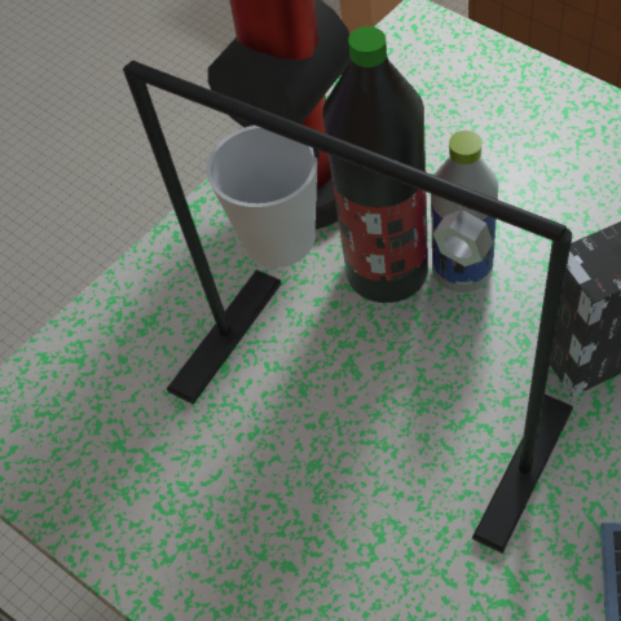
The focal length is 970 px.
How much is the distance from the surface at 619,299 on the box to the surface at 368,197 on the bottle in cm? 23.9 cm.
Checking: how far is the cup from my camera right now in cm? 70.8 cm.
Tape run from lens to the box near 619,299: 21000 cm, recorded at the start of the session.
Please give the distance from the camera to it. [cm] I think there's been a mix-up: it looks like 82.5 cm, not 21000 cm.
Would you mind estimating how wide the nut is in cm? 3.5 cm.
